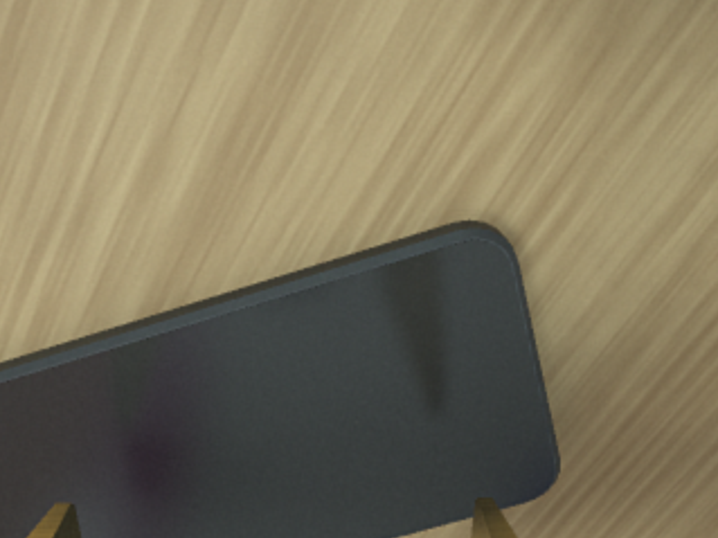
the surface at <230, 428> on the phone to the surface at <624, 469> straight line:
0.103 metres
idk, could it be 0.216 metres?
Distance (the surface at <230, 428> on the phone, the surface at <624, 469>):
0.103 metres
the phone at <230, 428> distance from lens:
0.167 metres
